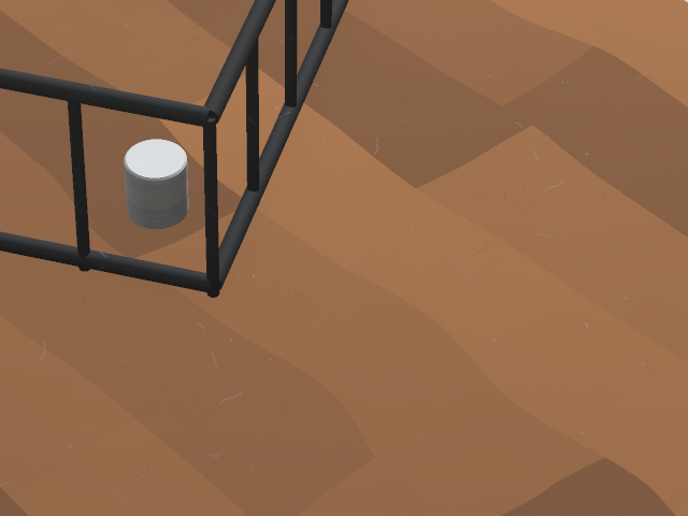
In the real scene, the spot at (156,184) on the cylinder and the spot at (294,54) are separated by 8.2 centimetres, point to point.
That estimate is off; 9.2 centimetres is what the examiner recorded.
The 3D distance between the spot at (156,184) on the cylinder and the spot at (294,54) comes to 9.2 centimetres.
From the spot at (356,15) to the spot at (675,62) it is 14.8 centimetres.
